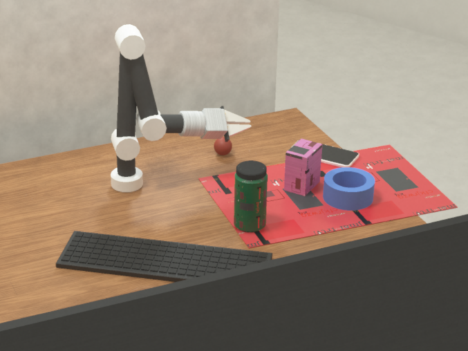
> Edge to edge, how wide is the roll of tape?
0.4 feet
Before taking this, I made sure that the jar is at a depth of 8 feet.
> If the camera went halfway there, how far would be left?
4 feet
